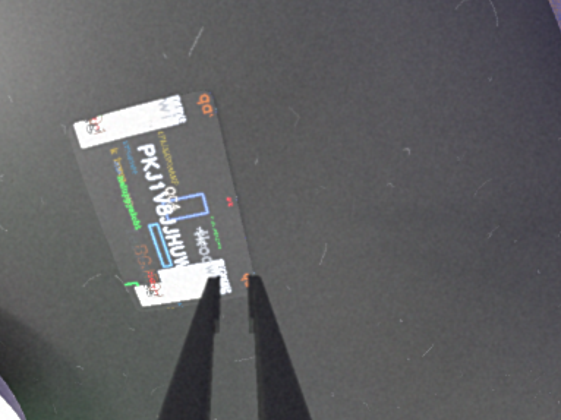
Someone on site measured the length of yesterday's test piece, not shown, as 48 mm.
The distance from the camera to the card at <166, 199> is 141 mm.
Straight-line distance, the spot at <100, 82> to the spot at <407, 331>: 176 mm.
